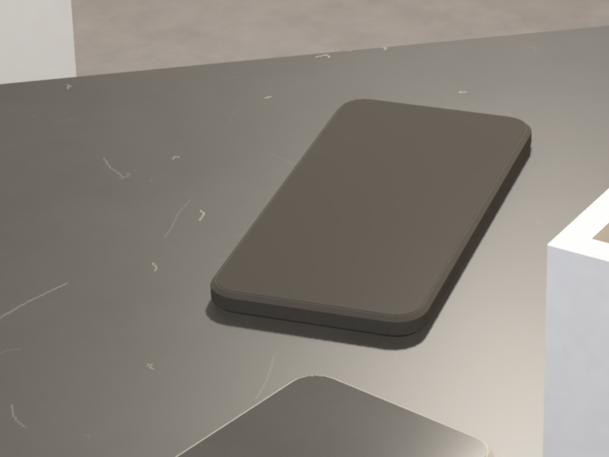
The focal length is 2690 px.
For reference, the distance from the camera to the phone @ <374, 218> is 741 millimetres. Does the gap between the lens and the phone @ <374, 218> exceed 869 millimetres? Nope
